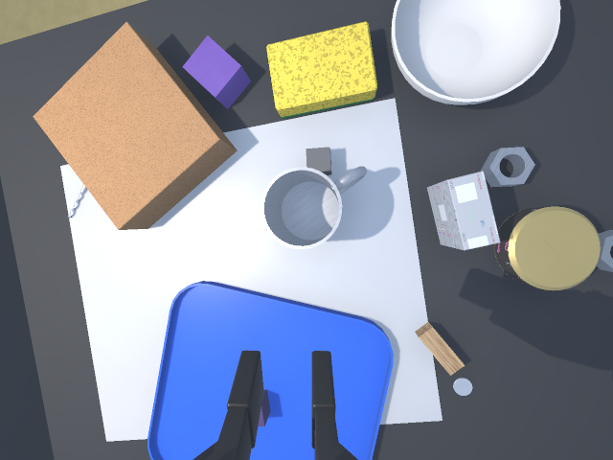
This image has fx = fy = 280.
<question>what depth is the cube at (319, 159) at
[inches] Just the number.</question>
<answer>12.4</answer>
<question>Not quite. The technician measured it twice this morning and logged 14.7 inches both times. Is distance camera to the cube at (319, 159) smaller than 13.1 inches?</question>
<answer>no</answer>
